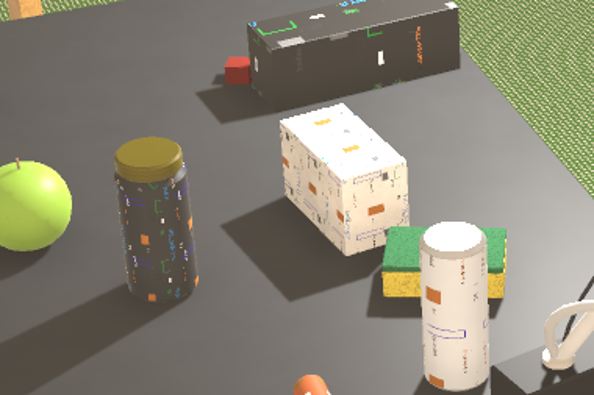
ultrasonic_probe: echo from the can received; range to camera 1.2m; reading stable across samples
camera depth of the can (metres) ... 1.2
